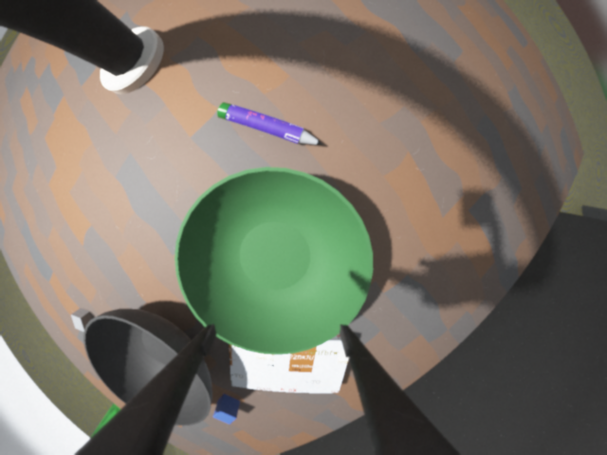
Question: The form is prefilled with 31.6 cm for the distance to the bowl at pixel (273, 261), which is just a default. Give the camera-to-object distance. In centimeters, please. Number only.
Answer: 24.4

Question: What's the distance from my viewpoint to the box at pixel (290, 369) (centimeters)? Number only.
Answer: 25

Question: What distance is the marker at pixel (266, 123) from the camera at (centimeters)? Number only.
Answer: 20.7

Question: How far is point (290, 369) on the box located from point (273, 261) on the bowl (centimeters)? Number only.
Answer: 13.5

